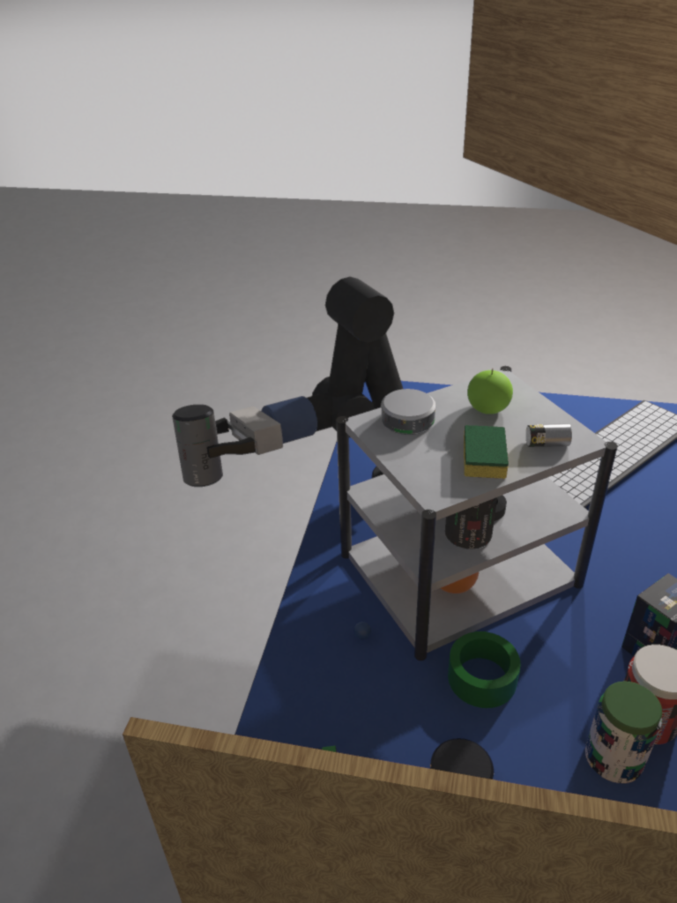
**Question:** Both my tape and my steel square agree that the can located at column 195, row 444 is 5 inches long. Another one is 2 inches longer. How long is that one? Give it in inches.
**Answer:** 7 inches

